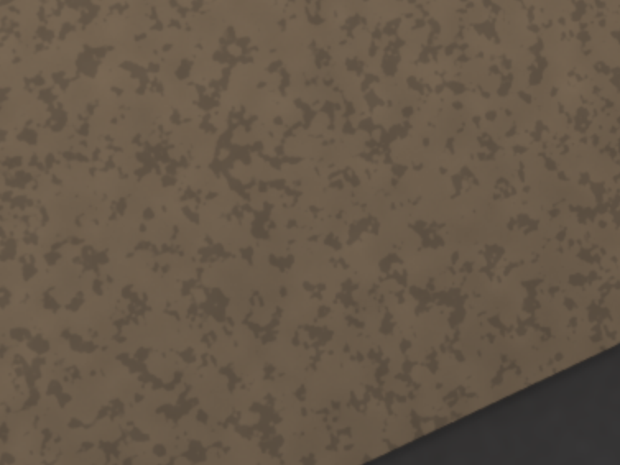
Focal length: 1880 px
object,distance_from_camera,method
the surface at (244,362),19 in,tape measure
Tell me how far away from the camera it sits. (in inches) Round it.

19 in

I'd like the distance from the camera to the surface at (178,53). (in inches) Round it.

Approximately 19 in

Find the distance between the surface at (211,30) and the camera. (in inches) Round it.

Approximately 19 in

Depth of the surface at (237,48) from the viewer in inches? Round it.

Approximately 19 in

